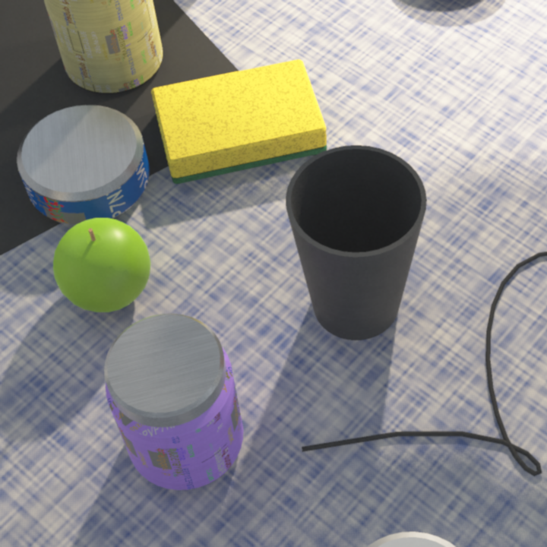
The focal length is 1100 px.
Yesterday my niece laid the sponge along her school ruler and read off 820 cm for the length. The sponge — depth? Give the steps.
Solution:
820 cm can't be right, so I'll go by the picture.
Actual size: about 11.1 cm
Endpoints: (162, 136), (316, 103)
Size in the image = sqrt((316 - 162)^2 + (136 - 103)^2) = 157 px
Distance = focal length * actual size / size in the image = 1100 * 11.1 / 157 = 77.8 cm
